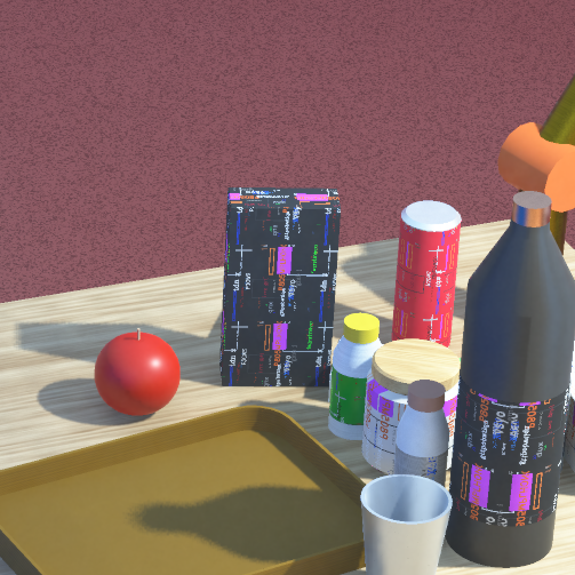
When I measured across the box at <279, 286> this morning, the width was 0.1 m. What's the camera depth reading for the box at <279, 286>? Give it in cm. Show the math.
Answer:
Real span = 10.0 cm (as stated)
Edge pixels: (223, 284), (335, 290)
Span in the image = sqrt((335 - 223)**2 + (290 - 284)**2) = 112 px
Focal length ~ 3270 px
Depth = focal length * real span / span in the image = 3270 * 10.0 / 112 = 292.0 cm
